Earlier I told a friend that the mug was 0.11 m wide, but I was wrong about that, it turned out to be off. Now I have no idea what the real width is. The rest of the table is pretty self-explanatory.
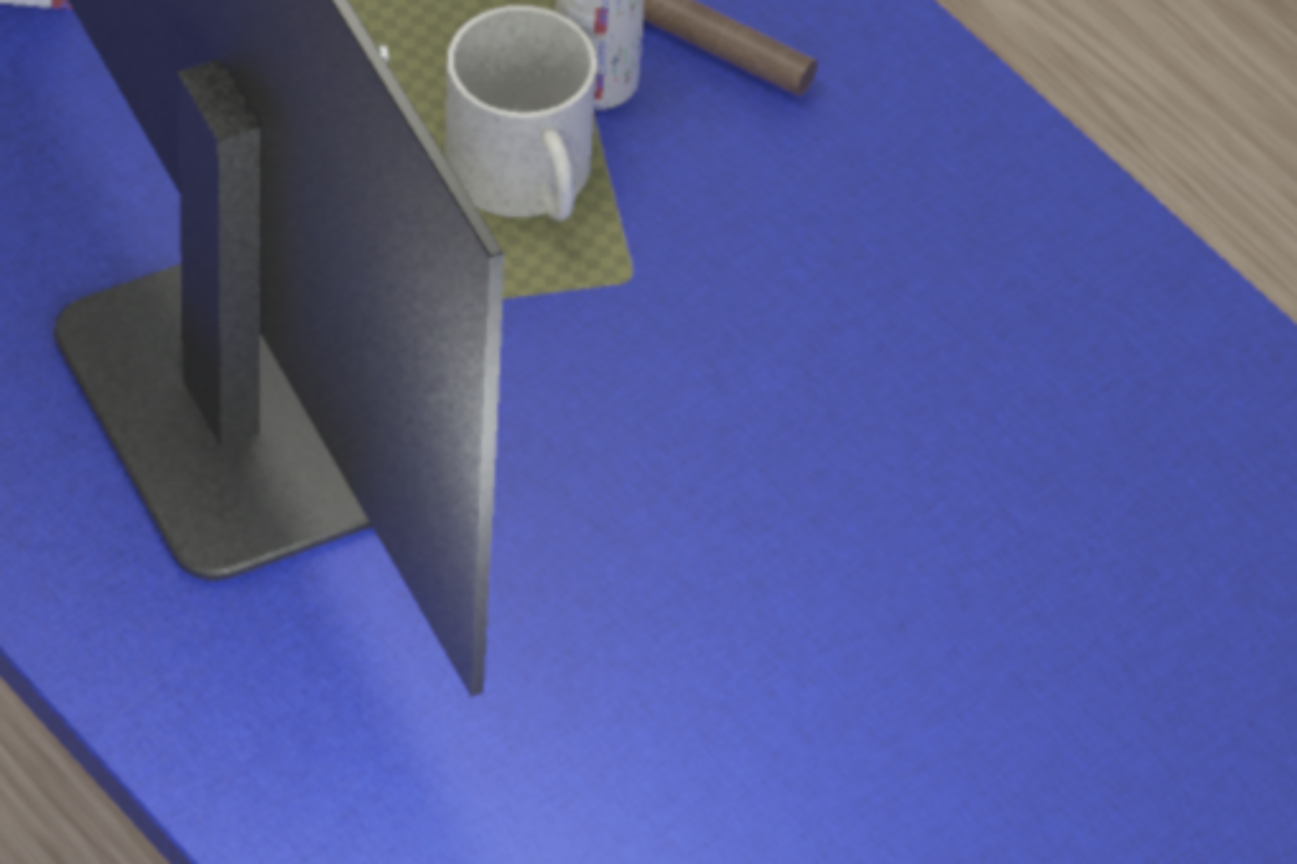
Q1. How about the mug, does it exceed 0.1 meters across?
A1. No

